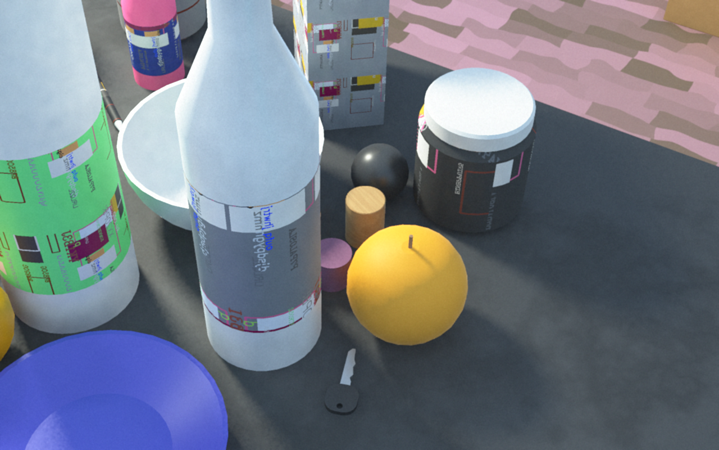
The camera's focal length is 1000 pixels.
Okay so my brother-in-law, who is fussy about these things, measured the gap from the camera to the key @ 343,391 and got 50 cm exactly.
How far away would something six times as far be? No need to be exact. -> 300 cm
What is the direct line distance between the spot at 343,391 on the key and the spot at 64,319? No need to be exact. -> 15 cm
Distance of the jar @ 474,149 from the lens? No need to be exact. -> 53 cm
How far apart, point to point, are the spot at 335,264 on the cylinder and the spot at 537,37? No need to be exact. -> 141 cm
